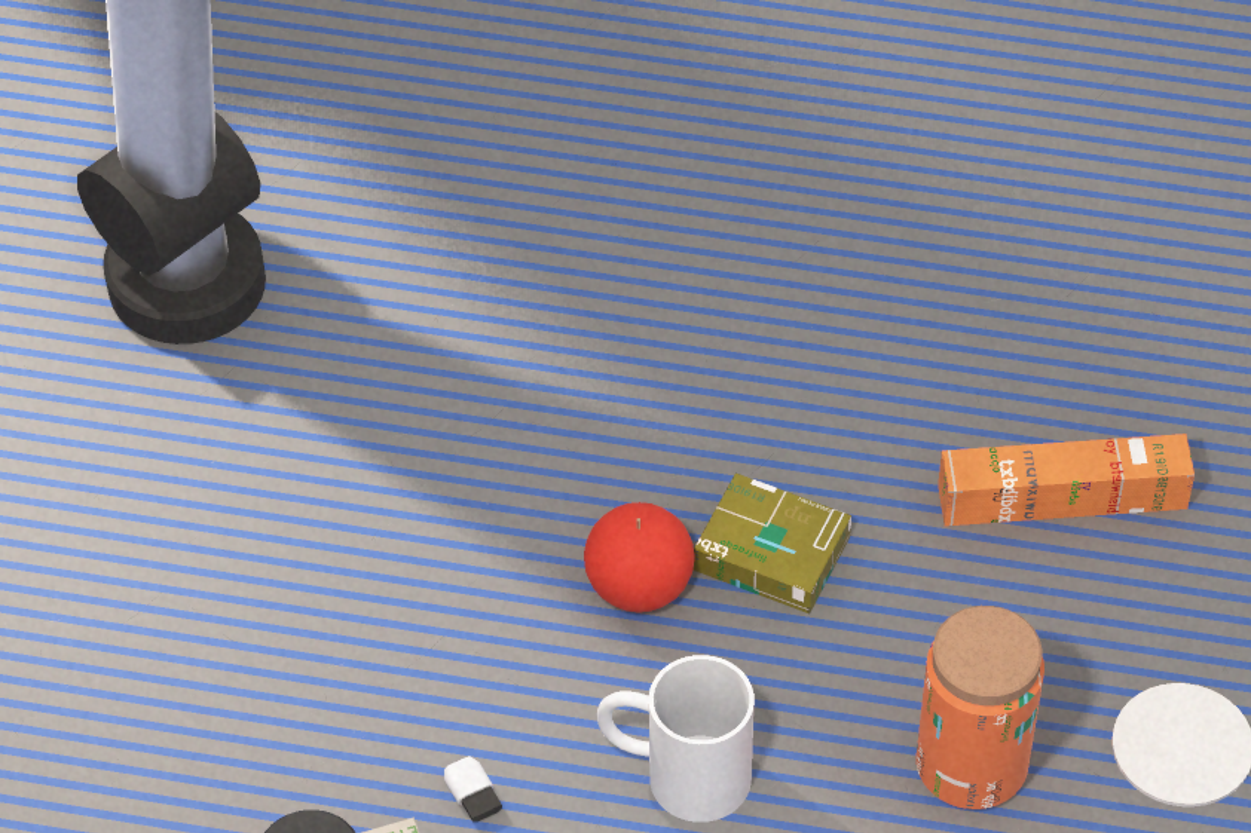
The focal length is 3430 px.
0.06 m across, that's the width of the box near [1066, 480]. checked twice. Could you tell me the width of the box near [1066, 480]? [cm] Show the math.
Real size = 6.0 cm, as given
So the width is 6.0 cm.
